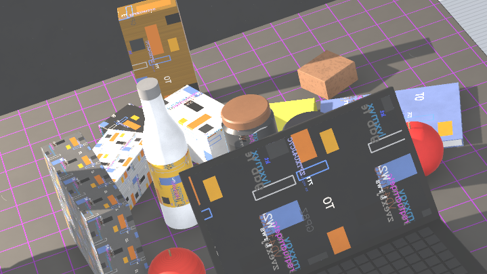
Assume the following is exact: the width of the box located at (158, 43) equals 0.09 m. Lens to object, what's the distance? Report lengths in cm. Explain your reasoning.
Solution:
Physical size ~ 9.0 cm (as stated)
Edge pixels: (129, 57), (187, 42)
Size in pixels = sqrt((187 - 129)**2 + (57 - 42)**2) = 60 px
Focal length ~ 1630 px
Depth = focal length * physical size / size in pixels = 1630 * 9.0 / 60 = 244.5 cm
